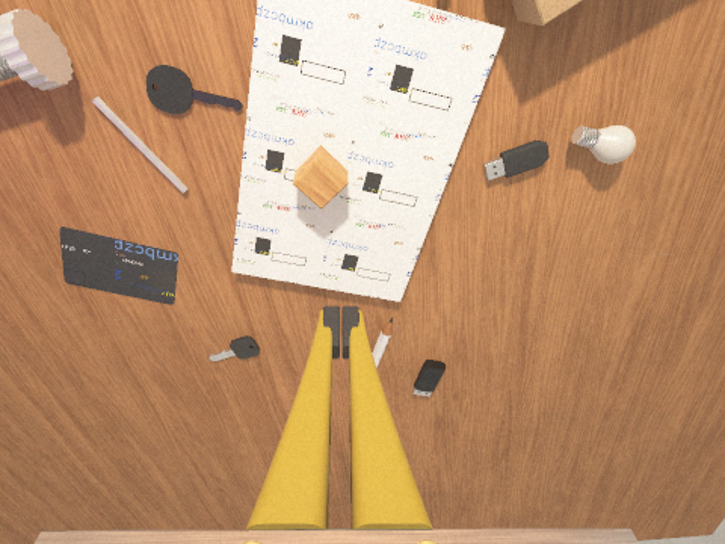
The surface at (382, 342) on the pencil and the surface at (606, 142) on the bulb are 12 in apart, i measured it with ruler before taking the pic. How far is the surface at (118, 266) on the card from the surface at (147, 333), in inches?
3.9 in
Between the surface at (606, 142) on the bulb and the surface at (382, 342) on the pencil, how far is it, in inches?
12 in
